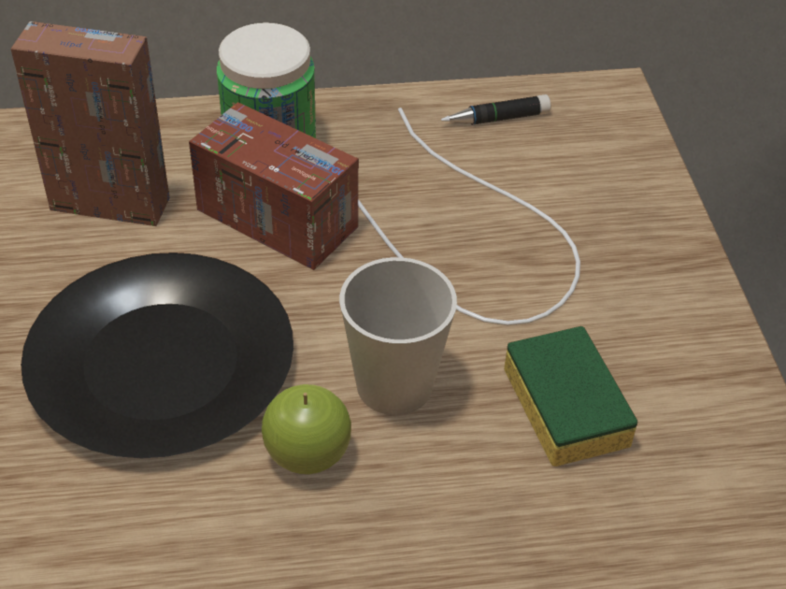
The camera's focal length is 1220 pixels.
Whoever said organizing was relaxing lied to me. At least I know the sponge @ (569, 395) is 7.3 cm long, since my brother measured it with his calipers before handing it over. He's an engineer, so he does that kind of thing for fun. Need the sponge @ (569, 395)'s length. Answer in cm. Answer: The overall length of the sponge @ (569, 395) works out to 7.3 cm.
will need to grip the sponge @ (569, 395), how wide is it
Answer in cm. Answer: Measured across, the sponge @ (569, 395) comes to 4.9 cm.
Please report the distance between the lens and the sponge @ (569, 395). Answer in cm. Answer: The z-distance from the camera to the sponge @ (569, 395) is 63.3 cm.
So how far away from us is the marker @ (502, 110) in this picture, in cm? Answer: The depth of the marker @ (502, 110) is 81.5 cm.
